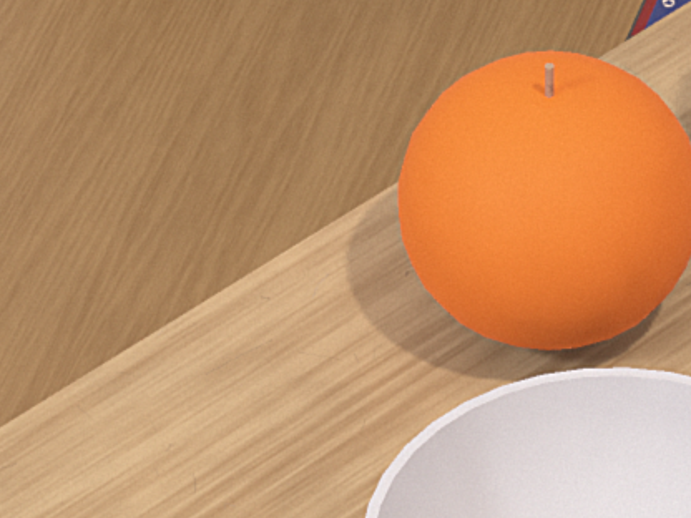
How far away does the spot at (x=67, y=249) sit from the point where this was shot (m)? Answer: Looks like 2.74m.
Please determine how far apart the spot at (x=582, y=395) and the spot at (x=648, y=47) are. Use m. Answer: It's about 0.2m.
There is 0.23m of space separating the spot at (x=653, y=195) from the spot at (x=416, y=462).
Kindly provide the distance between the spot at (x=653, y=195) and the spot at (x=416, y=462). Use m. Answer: According to the information above, 0.23m.
